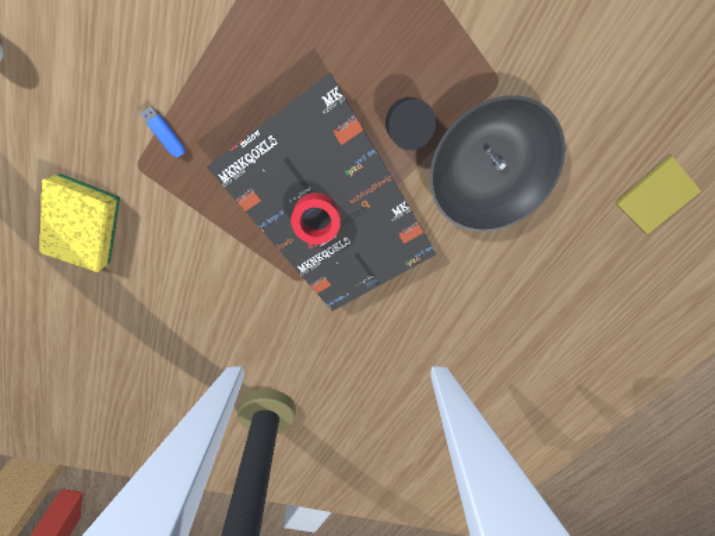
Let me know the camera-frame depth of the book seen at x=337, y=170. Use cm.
Close to 32.7 cm.
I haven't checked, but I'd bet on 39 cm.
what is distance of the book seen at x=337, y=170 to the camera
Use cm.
Somewhere near 32.7 cm.
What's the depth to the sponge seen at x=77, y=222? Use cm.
Looks like 34.6 cm.
